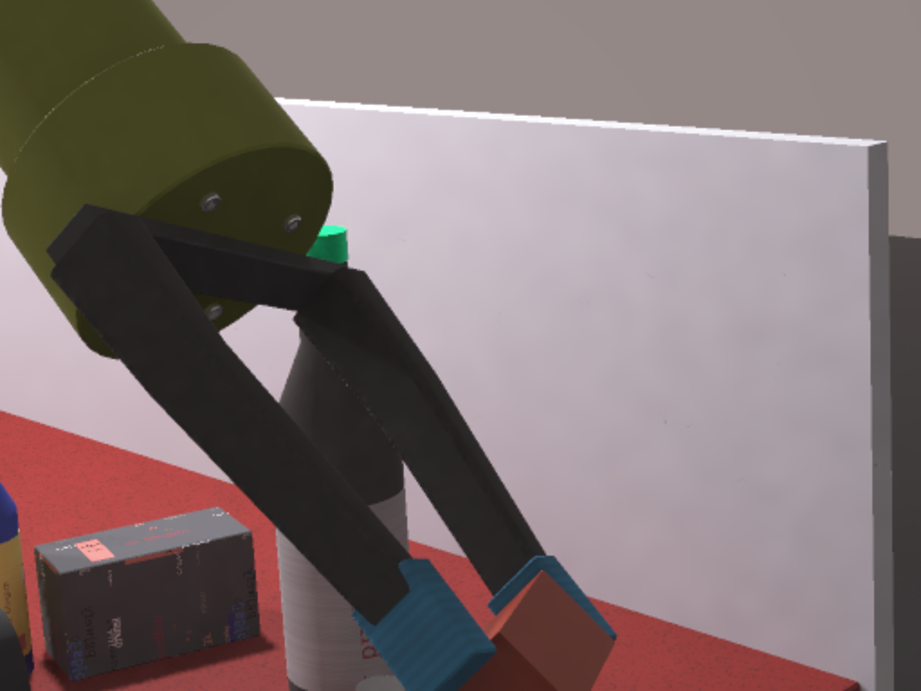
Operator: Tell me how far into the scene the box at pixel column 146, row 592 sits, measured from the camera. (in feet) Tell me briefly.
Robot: About 4 feet.
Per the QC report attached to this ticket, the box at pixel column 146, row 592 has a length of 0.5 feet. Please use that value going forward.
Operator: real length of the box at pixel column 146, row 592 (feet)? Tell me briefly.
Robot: 0.5 feet, going by the figure you gave.
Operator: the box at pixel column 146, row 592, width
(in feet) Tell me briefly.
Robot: 0.3 feet
